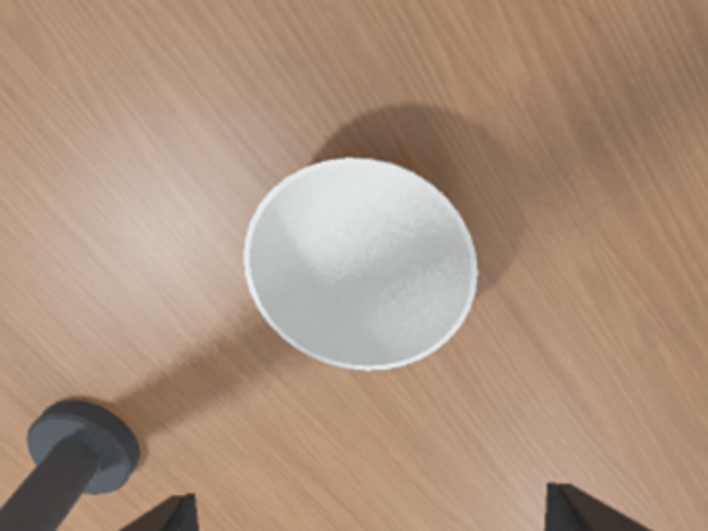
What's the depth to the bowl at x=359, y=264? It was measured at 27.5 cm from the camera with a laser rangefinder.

27.5 cm.

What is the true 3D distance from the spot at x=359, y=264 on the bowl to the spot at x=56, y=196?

~15.3 cm.

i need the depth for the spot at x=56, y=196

~28.8 cm.

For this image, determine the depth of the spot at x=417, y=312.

~27.2 cm.

